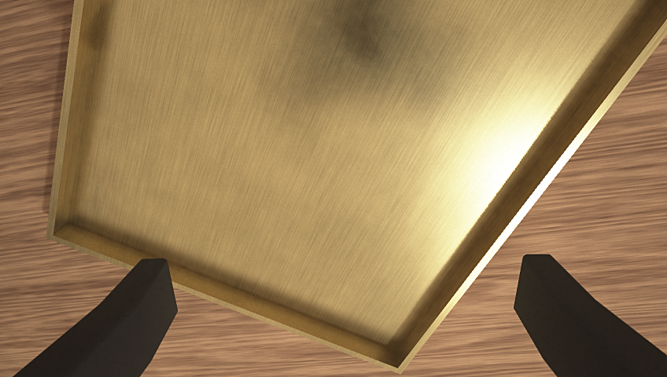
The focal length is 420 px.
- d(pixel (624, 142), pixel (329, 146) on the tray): 148 mm
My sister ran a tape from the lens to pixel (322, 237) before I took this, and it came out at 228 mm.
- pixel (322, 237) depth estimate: 228 mm
